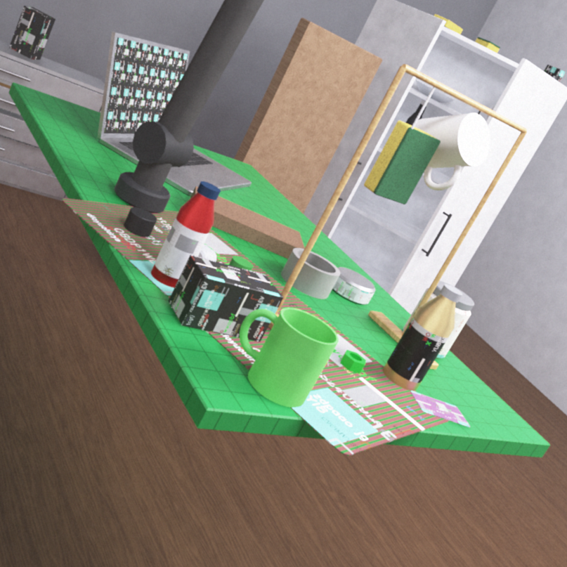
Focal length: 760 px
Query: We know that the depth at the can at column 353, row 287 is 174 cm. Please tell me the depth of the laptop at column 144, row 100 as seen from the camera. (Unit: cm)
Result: 211.4 cm.
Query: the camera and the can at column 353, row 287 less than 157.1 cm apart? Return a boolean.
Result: False
